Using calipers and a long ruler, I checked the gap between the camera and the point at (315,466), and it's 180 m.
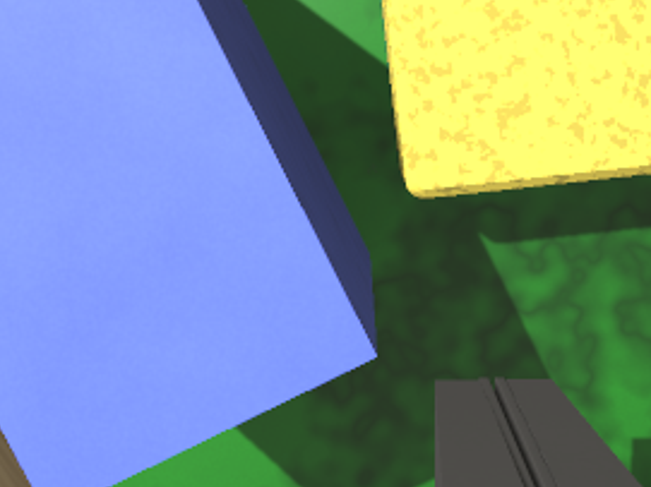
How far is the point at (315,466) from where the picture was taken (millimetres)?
About 185 mm, going by the photo. Is 180 m a typo?
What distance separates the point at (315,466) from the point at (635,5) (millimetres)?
124 mm.
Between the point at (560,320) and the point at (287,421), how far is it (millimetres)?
67 mm.
